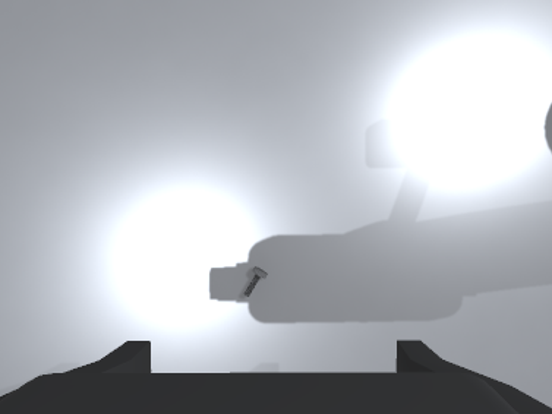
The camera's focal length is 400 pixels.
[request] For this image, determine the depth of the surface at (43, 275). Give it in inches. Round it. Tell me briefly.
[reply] 10 in, roughly.
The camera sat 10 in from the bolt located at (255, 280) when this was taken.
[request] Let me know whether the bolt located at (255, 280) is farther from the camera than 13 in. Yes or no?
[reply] no
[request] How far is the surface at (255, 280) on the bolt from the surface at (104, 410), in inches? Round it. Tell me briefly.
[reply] Straight line: 7 in.
